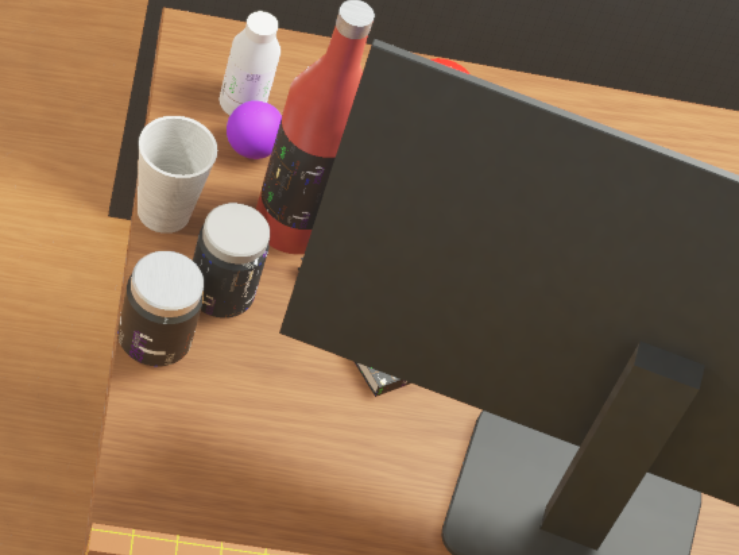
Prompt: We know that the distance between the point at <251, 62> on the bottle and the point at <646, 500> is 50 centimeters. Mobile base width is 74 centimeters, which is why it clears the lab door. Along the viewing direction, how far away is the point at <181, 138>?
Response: 173 centimeters

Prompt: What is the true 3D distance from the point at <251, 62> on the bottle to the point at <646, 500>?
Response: 50 centimeters

